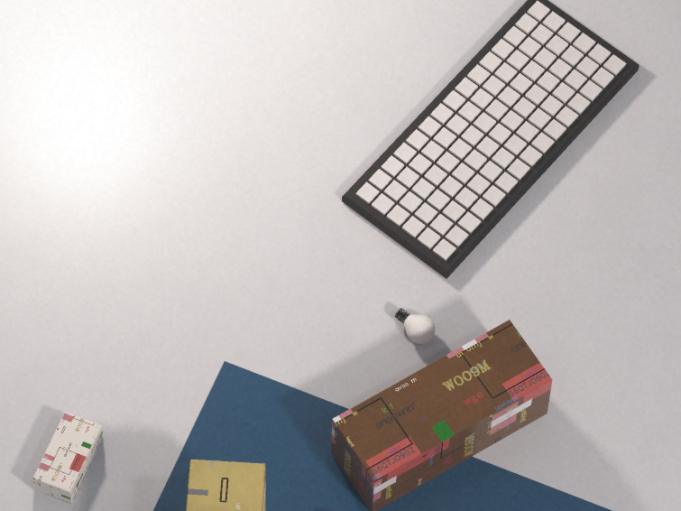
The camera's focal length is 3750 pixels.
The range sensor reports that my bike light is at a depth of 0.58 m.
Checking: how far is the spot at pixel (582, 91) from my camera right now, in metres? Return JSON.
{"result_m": 3.7}
